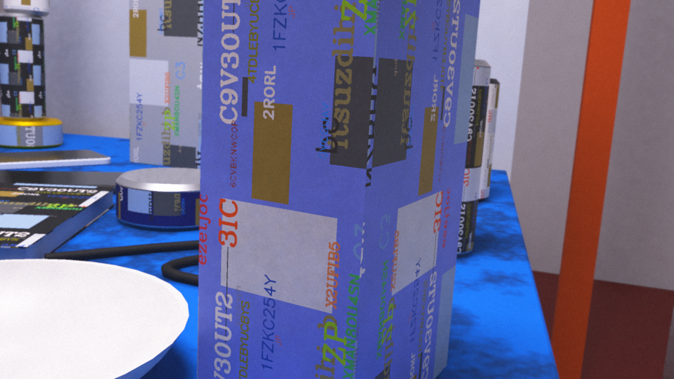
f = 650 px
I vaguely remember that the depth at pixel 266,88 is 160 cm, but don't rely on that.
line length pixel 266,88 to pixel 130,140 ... 61.7 cm
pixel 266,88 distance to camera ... 19.2 cm
